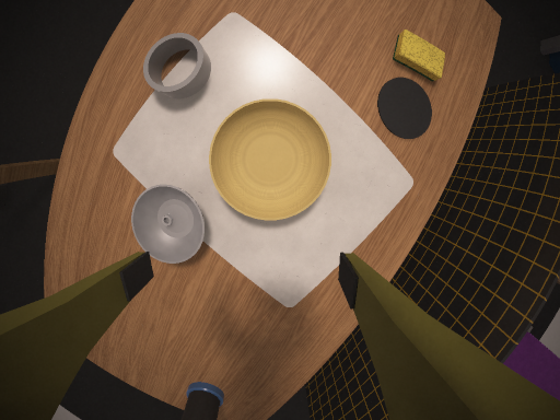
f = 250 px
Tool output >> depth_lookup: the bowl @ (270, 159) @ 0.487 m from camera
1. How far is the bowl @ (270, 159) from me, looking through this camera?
0.487 m
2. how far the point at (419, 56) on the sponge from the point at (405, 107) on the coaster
0.126 m
